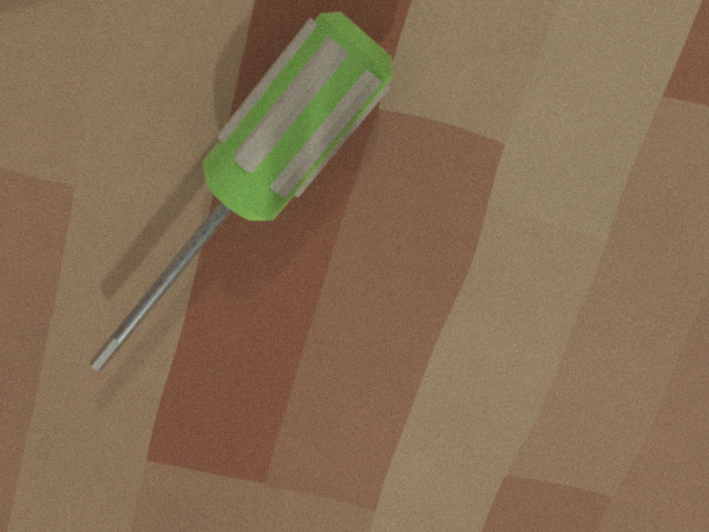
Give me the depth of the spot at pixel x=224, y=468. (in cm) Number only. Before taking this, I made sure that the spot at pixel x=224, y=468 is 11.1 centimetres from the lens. 11.1
